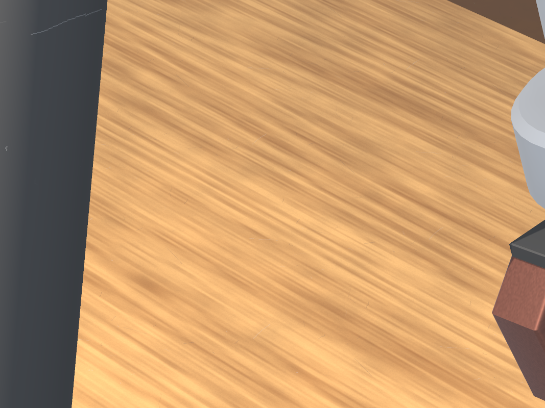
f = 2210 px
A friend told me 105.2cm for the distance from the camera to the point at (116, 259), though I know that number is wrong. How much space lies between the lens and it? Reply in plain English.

In camera coordinates, the point at (116, 259) has a depth of 131.8cm.

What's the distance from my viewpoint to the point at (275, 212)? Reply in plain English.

Along the camera's viewing axis, the point at (275, 212) is 136.8cm out.

